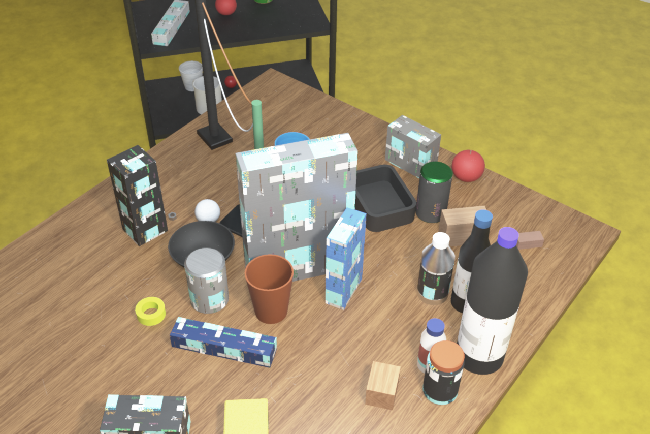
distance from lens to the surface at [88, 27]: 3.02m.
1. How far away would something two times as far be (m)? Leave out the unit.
6.04
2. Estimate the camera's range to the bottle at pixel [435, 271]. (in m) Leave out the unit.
1.21
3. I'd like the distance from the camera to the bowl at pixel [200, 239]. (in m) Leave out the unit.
1.35
